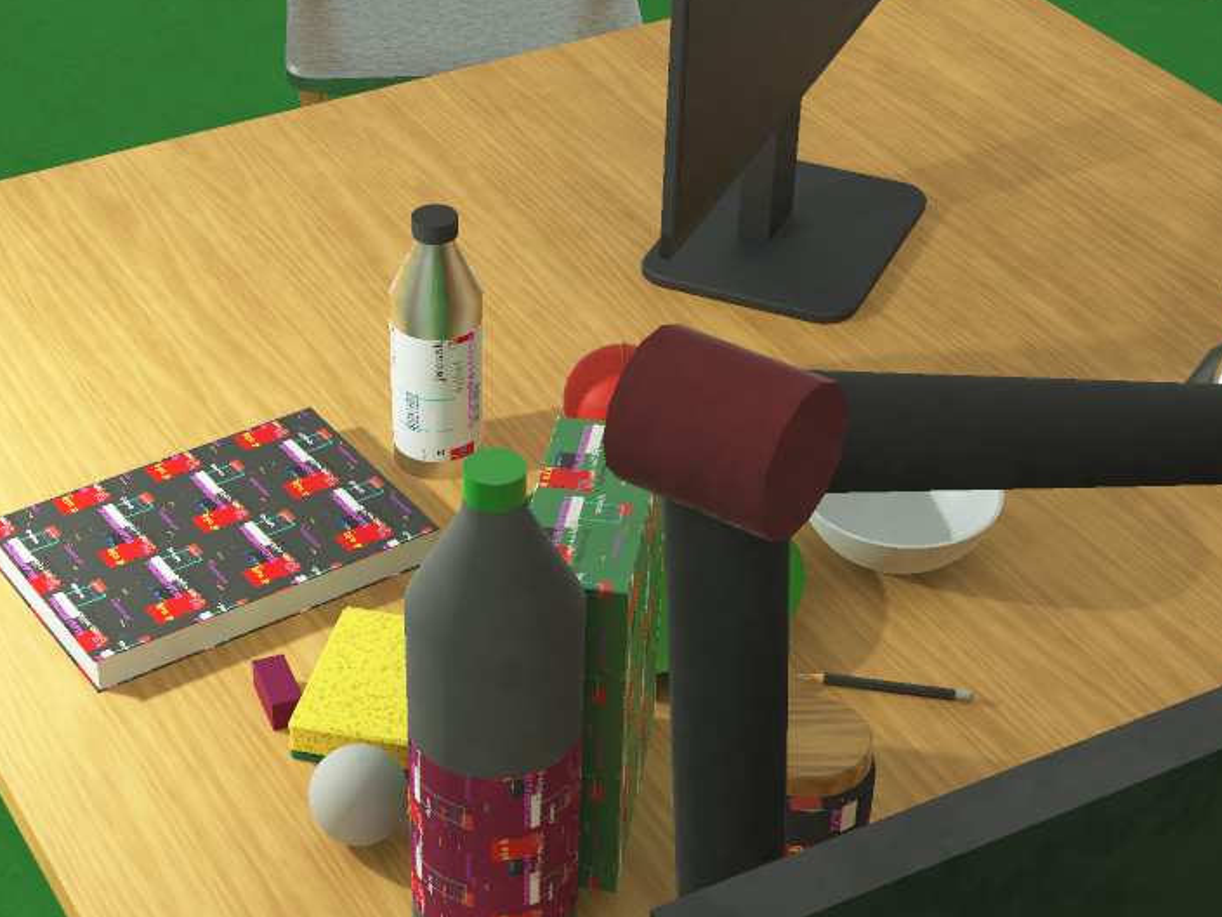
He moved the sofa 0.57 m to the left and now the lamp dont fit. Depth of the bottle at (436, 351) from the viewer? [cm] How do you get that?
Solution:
Actual span ≈ 5.9 cm
Edge pixels: (391, 342), (481, 342)
Span in the image = 481 - 391 = 90 px
Focal length ≈ 2470 px
Depth = focal length * actual span / span in the image = 2470 * 5.9 / 90 = 161.9 cm
